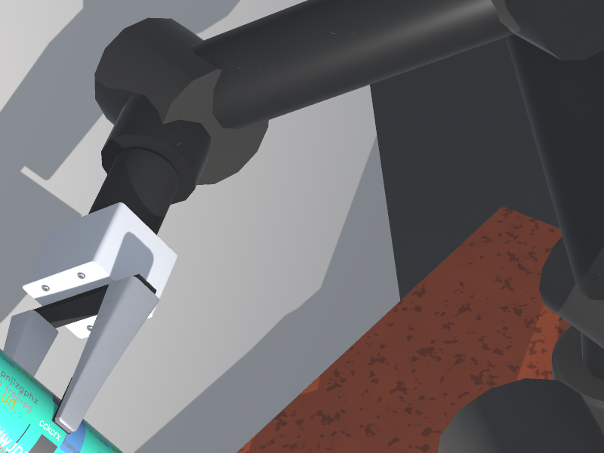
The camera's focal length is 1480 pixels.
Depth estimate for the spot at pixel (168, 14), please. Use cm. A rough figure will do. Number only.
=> 122
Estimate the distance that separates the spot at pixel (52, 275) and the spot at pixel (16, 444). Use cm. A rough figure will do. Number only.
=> 13
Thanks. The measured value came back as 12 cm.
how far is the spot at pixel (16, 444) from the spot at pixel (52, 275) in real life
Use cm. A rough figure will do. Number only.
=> 12
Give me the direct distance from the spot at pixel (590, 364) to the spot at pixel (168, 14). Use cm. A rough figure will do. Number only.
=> 41
